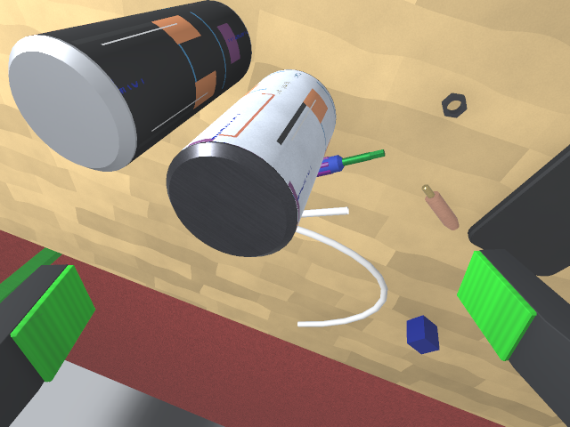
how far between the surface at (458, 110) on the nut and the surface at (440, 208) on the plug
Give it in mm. 73 millimeters
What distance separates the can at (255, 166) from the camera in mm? 123 millimeters
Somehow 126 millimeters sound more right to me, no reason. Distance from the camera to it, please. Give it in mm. 123 millimeters
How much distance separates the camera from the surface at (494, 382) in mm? 370 millimeters
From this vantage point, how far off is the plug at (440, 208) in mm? 235 millimeters
